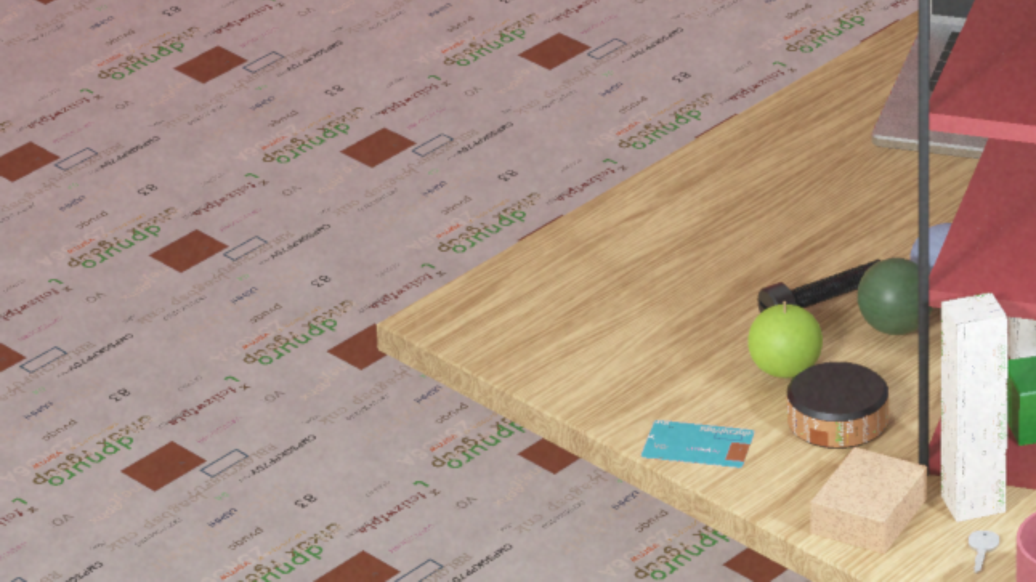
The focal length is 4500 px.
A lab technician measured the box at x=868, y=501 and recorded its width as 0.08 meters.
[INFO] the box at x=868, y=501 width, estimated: 0.08 meters
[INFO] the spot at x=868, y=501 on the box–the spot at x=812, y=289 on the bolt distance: 0.34 meters
